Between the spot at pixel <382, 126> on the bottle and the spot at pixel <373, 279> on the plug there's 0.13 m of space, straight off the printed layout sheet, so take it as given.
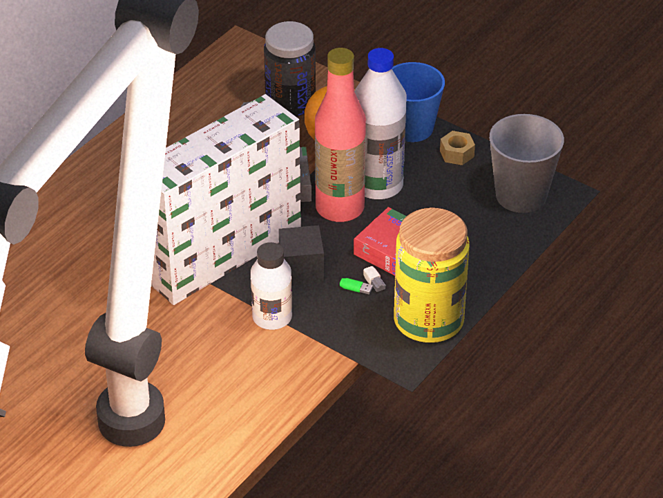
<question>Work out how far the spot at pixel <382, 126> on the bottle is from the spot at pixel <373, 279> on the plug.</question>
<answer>0.13 m</answer>
